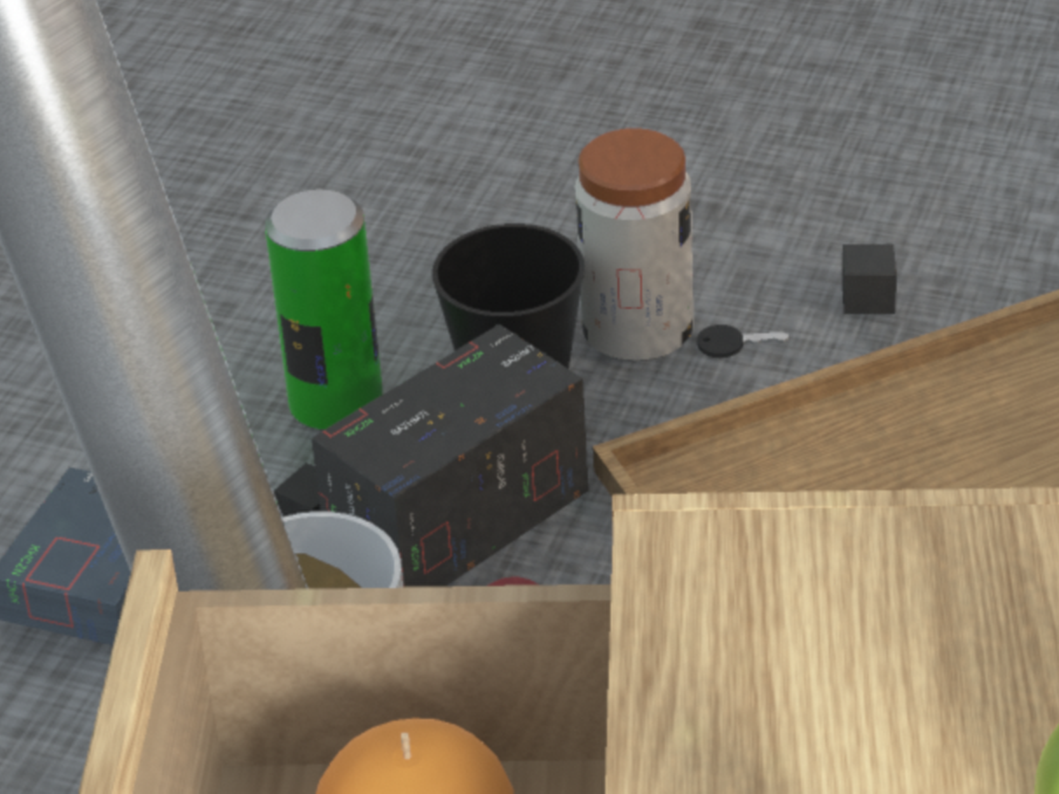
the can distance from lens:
1.44 metres
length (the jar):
0.13 metres
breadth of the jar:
0.06 metres
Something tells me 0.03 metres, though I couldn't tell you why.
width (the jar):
0.06 metres
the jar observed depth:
1.49 metres
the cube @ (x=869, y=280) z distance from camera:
1.56 metres
